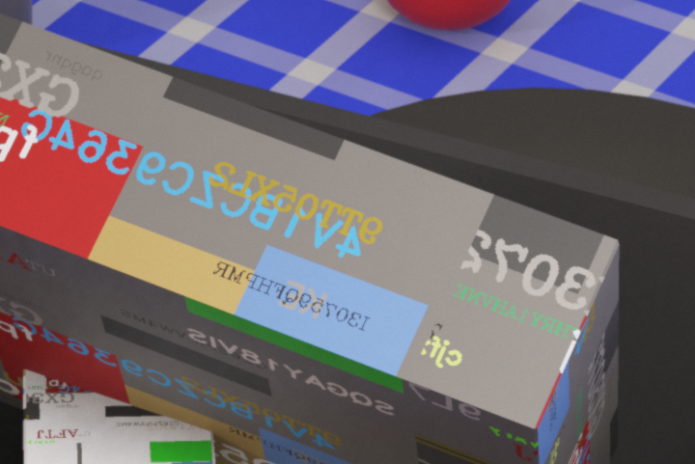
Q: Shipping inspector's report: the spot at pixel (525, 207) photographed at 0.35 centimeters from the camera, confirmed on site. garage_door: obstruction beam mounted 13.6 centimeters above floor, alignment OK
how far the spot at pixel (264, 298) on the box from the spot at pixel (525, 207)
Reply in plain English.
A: Around 7.7 centimeters, point to point.
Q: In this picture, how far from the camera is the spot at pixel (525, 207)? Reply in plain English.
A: 0.35 centimeters can't be right. It looks like about 110.5 centimeters.
